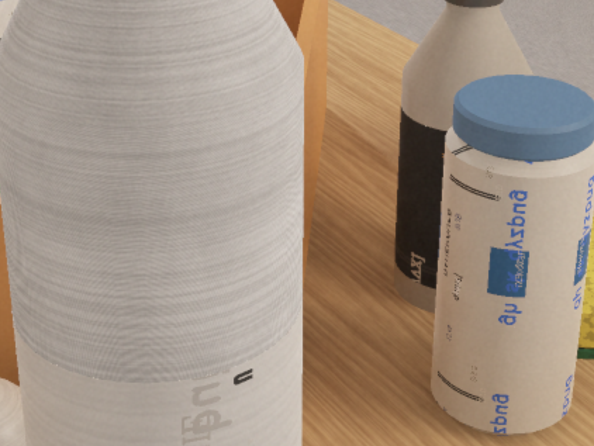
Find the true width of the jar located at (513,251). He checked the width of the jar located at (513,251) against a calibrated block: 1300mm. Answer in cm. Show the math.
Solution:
1300mm can't be right, so I'll go by the picture.
Depth ≈ 53.2 cm
Edges: (439, 250), (587, 259)
Size in the image = √((587 − 439)² + (259 − 250)²) = 148 px
Focal length ≈ 1240 px
True size = depth × size in the image / focal length = 53.2 × 148 / 1240 = 6.3 cm
